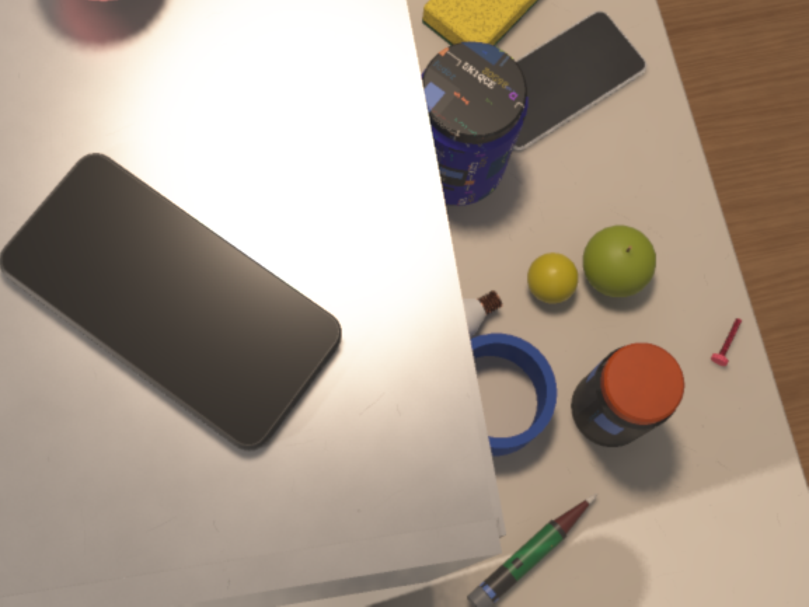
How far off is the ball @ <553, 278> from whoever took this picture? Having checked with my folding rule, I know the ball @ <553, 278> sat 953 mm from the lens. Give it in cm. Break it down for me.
Depth = 95.3 cm (your figure)
So the depth is 95.3 cm.
